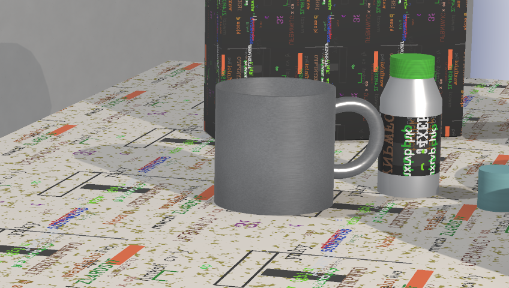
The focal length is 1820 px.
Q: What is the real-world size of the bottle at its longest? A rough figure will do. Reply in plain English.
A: Roughly 10 cm.
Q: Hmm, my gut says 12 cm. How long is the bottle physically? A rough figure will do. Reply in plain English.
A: 10 cm.
